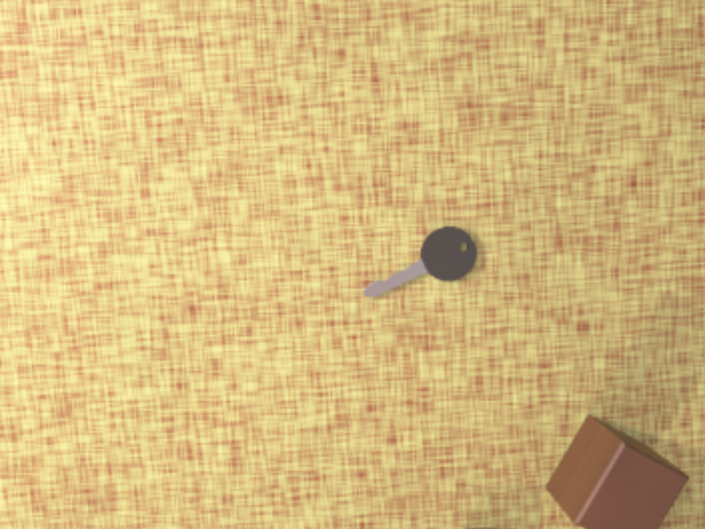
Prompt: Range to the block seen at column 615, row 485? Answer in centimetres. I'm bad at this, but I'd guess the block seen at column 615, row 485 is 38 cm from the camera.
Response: 34.9

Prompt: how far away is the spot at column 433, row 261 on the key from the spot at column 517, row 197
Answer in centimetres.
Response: 4.7

